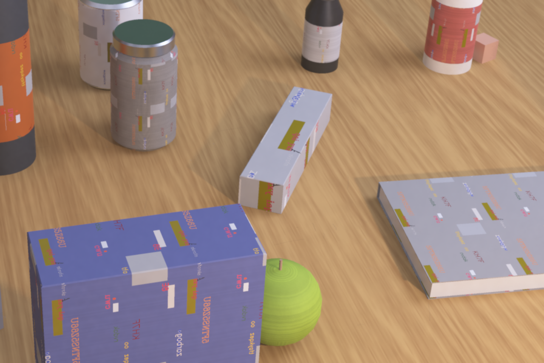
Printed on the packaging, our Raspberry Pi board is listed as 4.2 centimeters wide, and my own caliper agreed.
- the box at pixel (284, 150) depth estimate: 119.3 centimeters
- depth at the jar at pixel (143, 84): 119 centimeters
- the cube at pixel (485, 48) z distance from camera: 145.8 centimeters
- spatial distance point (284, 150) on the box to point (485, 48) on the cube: 39.4 centimeters
